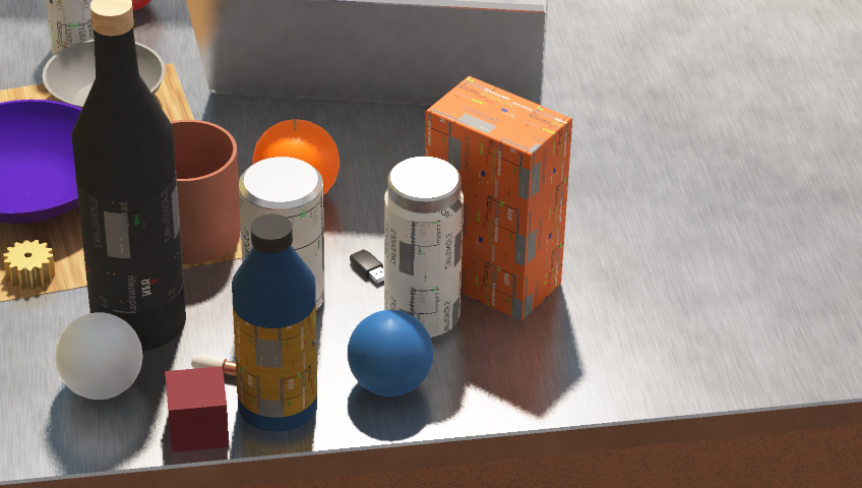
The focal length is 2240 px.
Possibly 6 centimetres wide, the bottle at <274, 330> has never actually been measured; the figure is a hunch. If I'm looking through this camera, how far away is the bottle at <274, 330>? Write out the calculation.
True size ≈ 6.0 cm
Opposite edges: (234, 324), (315, 320)
Apparent size = √((315 - 234)² + (324 - 320)²) = 81 px
Distance = focal length · true size / apparent size = 2240 · 6.0 / 81 = 165.9 cm
